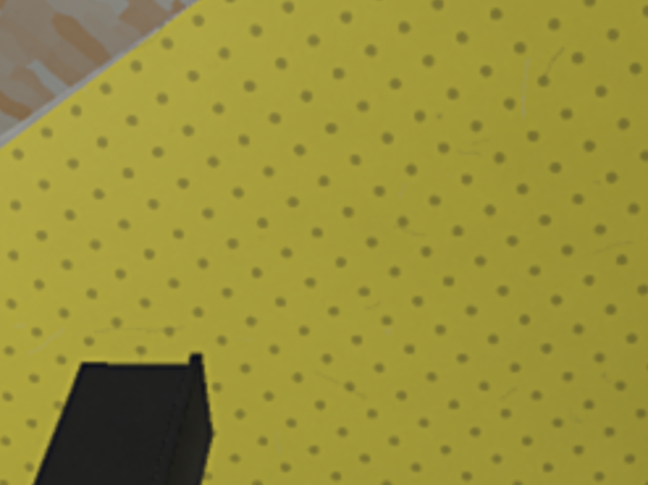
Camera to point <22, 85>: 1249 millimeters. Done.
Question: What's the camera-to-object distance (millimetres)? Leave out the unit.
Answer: 1249

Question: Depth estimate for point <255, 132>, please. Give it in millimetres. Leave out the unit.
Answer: 250

